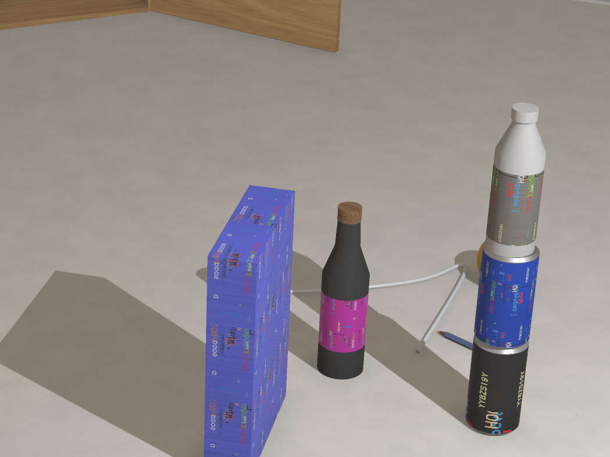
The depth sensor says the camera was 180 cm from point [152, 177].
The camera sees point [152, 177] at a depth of 180 cm.
